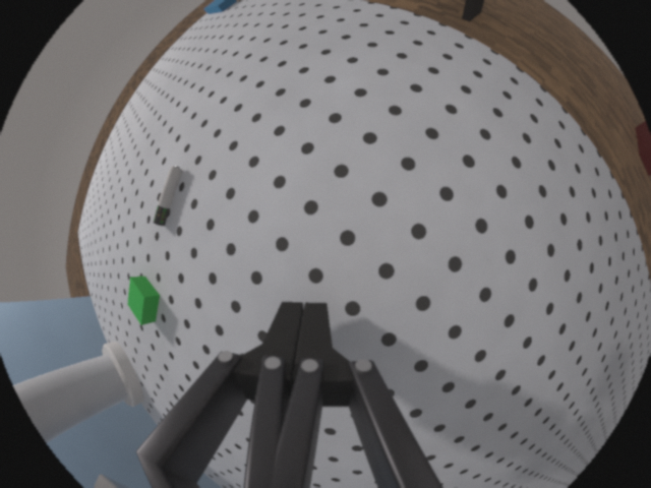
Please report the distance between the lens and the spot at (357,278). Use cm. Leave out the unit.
9.5
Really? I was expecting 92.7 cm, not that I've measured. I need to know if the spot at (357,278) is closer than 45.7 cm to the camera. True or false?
True
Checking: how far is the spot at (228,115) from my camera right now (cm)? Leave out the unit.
12
